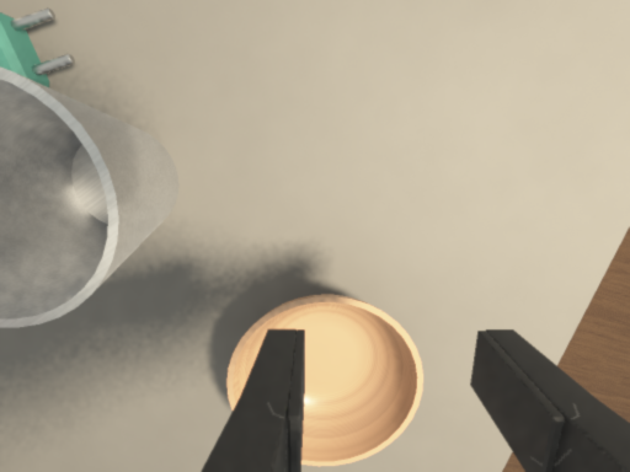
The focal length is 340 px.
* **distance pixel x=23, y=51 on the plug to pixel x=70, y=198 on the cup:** 6.7 centimetres.
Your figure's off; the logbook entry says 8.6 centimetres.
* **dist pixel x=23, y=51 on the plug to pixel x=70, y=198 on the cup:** 8.6 centimetres.
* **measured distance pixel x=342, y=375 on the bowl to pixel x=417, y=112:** 19.7 centimetres.
